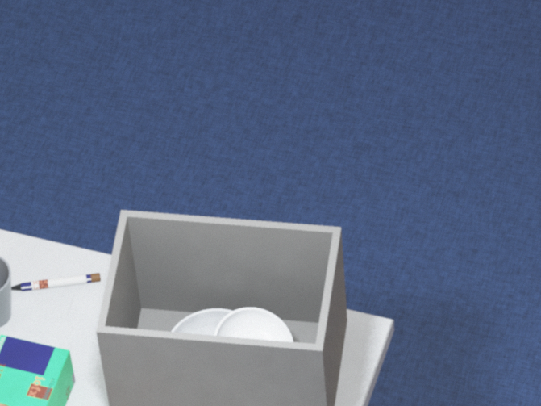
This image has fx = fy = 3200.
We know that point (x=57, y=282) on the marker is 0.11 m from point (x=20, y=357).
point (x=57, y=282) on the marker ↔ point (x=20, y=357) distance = 0.11 m
